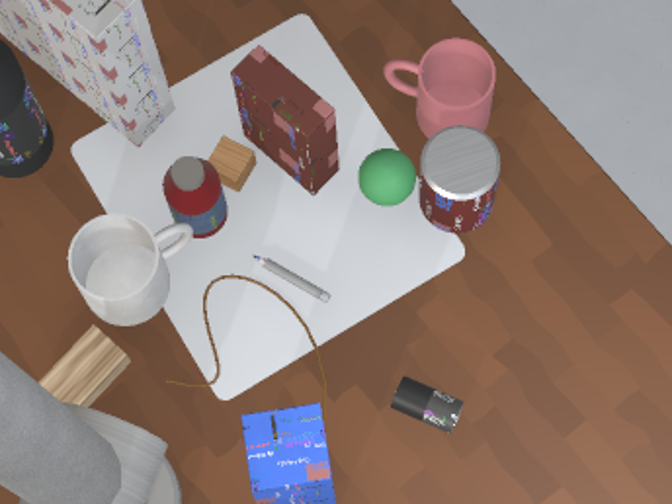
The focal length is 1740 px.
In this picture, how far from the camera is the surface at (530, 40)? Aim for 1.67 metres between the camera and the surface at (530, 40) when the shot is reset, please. 2.67 metres
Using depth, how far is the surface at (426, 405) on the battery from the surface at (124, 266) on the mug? 0.33 metres
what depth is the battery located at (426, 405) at 1.63 metres
